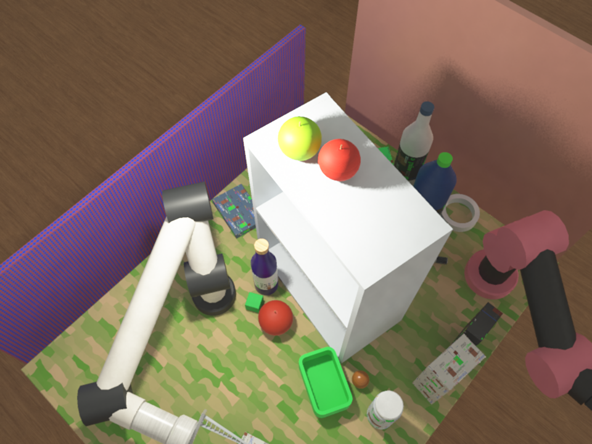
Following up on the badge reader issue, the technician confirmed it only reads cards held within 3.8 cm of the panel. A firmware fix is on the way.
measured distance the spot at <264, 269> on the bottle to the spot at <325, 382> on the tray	29.9 cm
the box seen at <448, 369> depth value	111.8 cm
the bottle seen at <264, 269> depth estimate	123.4 cm
